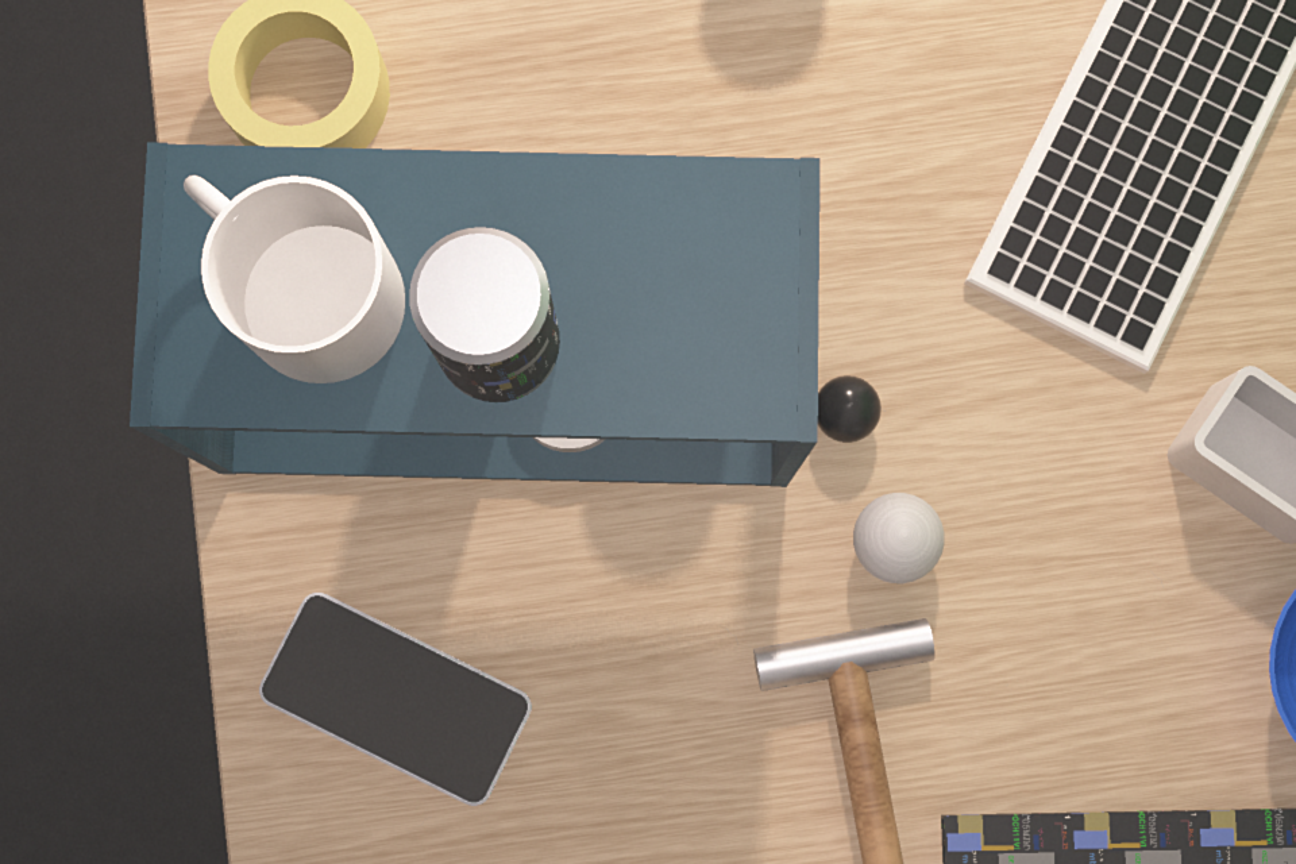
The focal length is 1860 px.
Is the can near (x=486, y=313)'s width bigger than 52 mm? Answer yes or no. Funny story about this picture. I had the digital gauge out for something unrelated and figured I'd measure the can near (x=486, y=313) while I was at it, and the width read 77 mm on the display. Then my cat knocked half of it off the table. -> yes
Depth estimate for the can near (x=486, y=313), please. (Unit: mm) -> 1074 mm
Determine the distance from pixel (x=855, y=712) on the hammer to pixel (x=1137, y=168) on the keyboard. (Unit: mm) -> 491 mm
